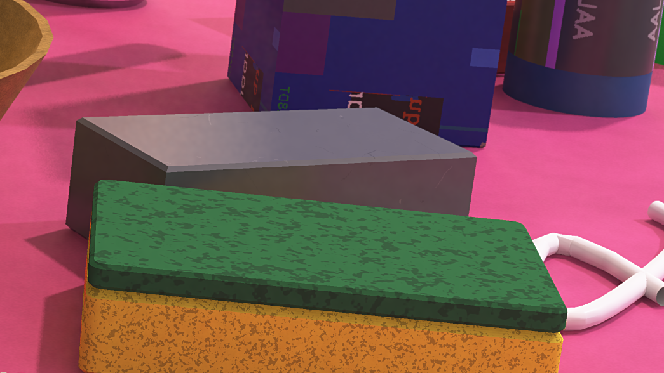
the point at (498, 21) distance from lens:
80.5 centimeters
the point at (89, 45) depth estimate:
88.8 centimeters
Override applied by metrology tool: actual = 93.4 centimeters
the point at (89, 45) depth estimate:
93.4 centimeters
